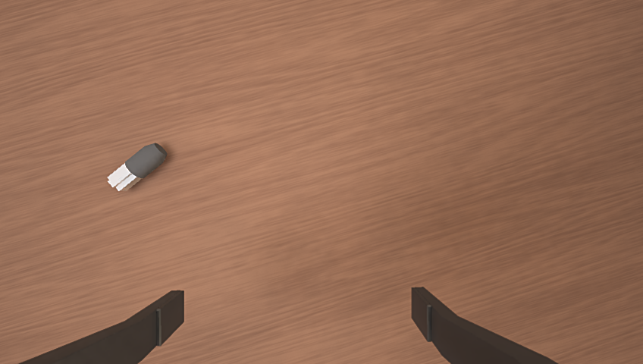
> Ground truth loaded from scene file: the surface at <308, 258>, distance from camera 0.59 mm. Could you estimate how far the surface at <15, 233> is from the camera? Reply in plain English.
The surface at <15, 233> sits about 170 mm away.
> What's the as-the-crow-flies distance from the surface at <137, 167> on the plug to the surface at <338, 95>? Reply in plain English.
~140 mm
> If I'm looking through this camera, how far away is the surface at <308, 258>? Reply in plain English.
That 0.59 mm doesn't fit this picture. I'd estimate 175 mm.
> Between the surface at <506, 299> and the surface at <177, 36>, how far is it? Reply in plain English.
roughly 295 mm
